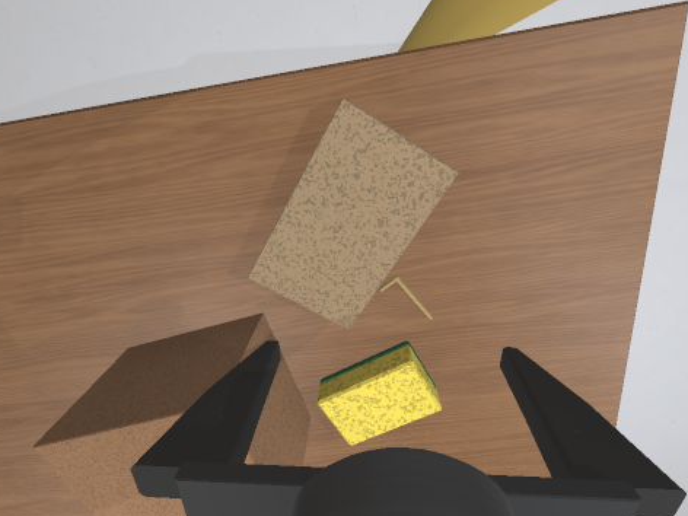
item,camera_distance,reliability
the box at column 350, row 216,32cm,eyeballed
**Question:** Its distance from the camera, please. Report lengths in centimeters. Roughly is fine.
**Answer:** approximately 23cm

